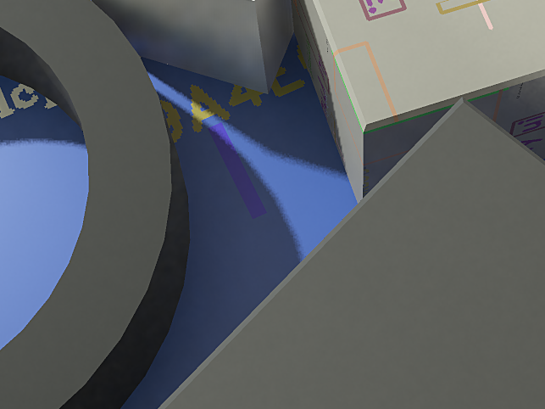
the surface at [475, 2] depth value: 197 mm
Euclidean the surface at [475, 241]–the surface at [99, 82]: 102 mm
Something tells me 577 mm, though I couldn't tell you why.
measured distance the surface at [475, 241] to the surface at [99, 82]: 102 mm
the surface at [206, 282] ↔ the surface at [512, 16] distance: 74 mm
